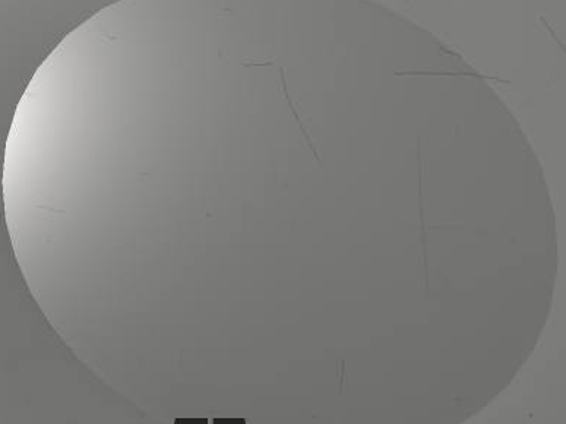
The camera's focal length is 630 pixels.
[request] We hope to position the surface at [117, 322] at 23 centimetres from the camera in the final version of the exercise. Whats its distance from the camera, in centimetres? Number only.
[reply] 19
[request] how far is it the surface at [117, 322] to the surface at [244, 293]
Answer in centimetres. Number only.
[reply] 4
